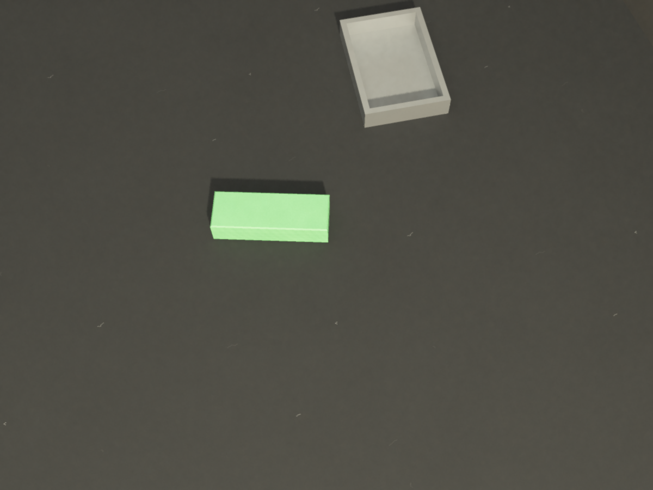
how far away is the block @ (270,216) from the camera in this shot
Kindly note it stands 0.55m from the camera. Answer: 0.55m
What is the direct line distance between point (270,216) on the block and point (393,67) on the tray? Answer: 0.168m
